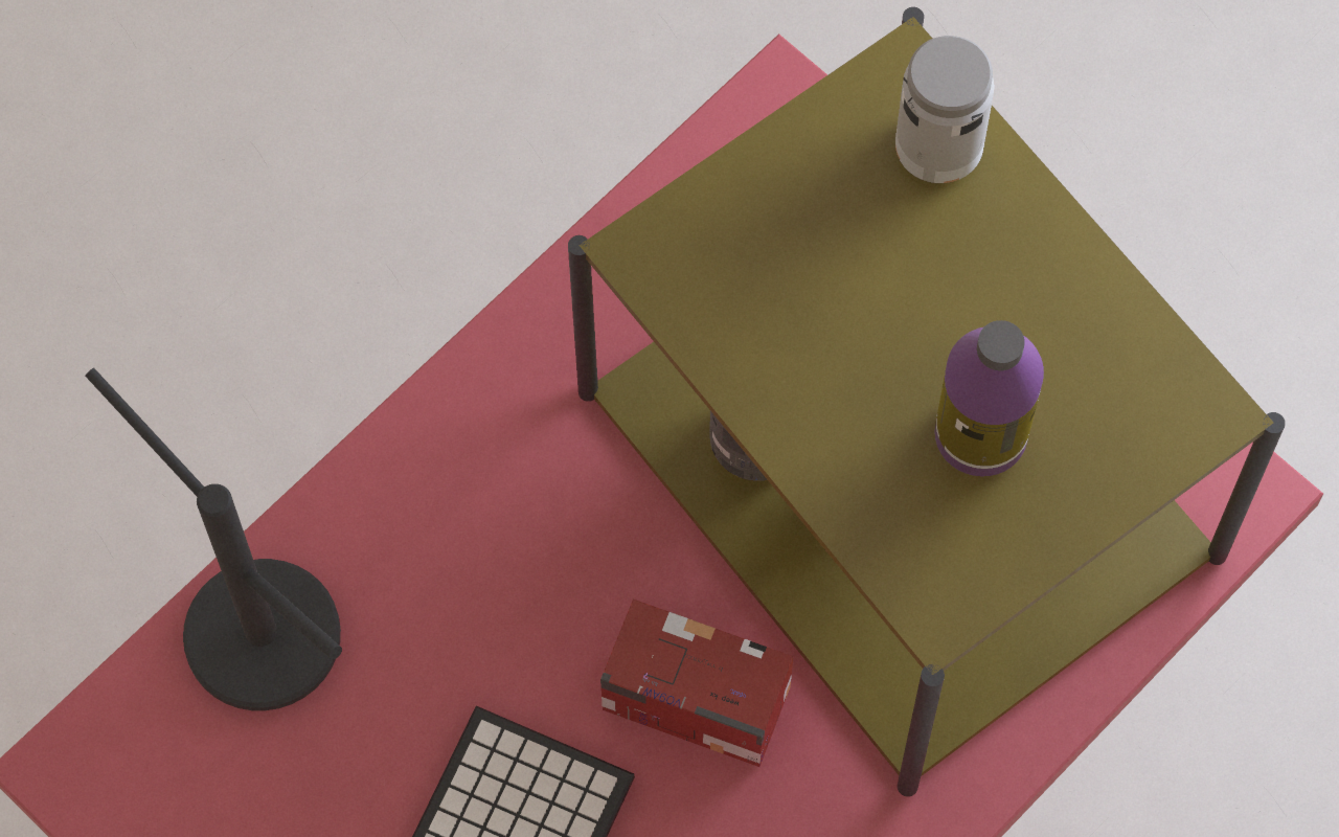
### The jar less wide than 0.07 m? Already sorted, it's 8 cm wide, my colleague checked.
no

